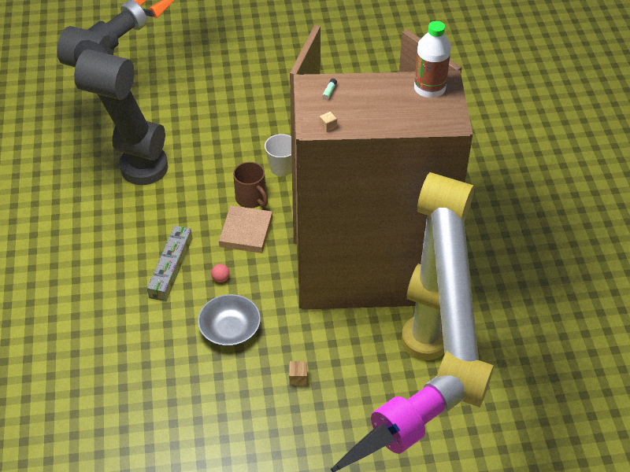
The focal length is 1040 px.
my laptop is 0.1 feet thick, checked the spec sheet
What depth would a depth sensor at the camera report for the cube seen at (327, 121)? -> about 6.4 feet
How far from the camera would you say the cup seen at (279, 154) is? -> about 8.7 feet
